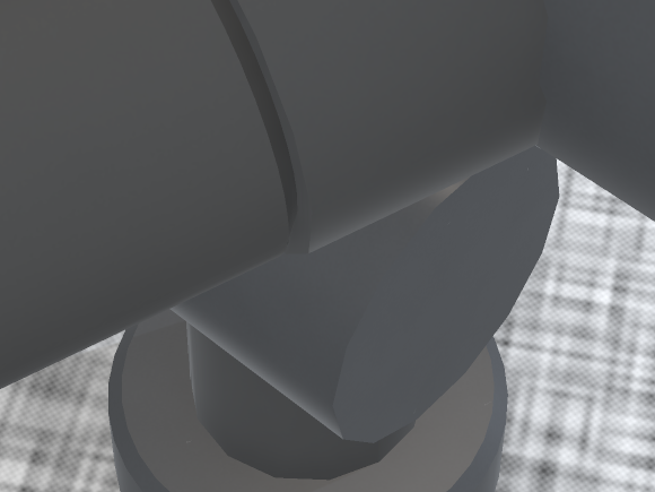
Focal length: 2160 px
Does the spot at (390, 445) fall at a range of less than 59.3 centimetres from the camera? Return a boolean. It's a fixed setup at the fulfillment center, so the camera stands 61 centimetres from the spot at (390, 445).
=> false
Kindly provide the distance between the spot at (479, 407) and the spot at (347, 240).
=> 13 centimetres
